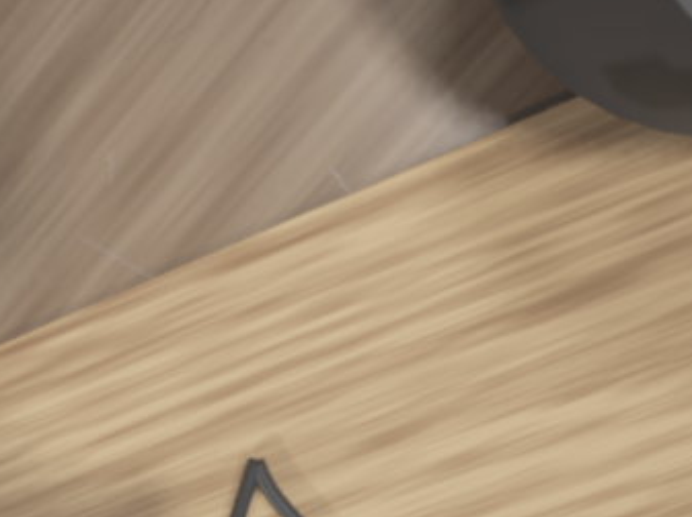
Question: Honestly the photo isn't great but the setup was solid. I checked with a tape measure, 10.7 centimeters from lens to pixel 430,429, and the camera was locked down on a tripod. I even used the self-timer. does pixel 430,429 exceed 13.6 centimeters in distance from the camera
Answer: No

